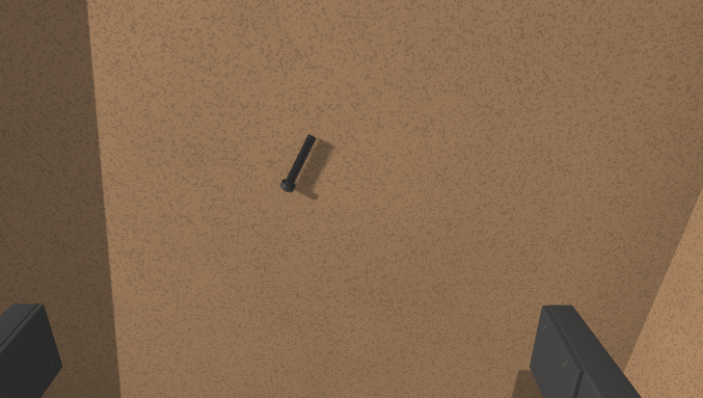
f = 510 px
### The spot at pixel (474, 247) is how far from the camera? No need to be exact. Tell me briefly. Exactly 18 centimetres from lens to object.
It's 18 centimetres away.

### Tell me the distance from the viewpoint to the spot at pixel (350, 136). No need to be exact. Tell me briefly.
It's 16 centimetres away.

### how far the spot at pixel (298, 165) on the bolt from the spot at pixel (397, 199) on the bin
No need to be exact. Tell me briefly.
It comes to 4 centimetres.

